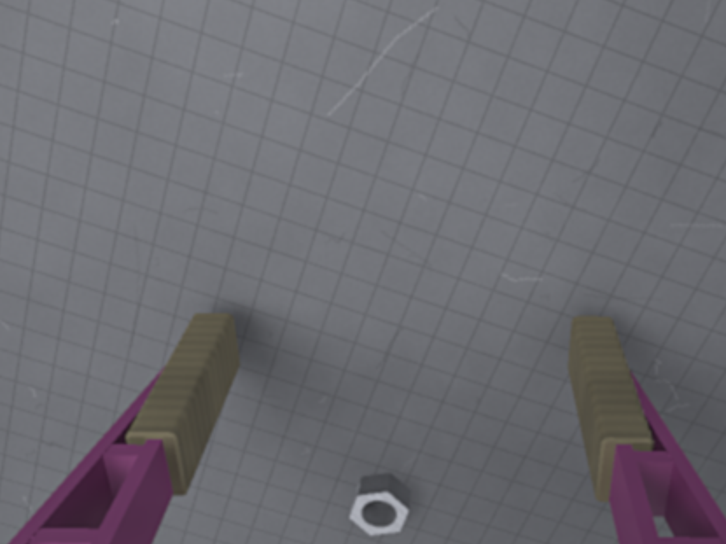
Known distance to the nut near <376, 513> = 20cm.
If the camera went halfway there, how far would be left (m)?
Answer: 0.1 m
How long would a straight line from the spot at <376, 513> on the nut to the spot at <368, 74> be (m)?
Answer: about 0.111 m
